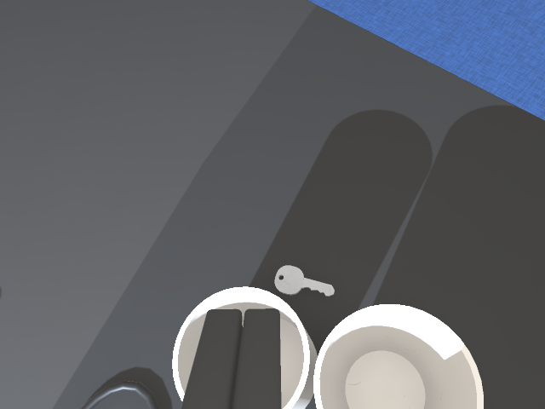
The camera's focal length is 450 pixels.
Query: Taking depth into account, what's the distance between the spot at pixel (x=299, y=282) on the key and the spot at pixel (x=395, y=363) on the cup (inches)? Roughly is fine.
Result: 3 inches.
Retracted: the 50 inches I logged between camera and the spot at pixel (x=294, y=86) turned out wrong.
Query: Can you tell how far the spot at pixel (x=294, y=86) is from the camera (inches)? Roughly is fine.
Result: 16 inches.
